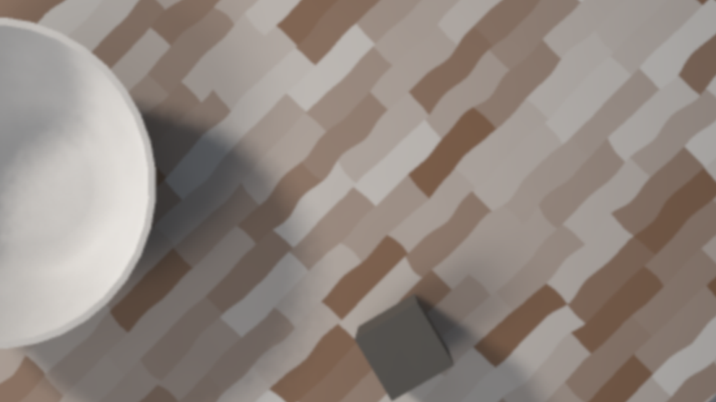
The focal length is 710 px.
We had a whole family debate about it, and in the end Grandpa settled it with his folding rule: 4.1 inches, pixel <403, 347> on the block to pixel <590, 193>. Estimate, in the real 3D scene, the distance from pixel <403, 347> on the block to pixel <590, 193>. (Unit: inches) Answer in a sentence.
From pixel <403, 347> on the block to pixel <590, 193> it is 4.1 inches.
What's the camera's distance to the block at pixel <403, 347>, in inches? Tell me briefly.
The depth at the block at pixel <403, 347> is 10.9 inches.
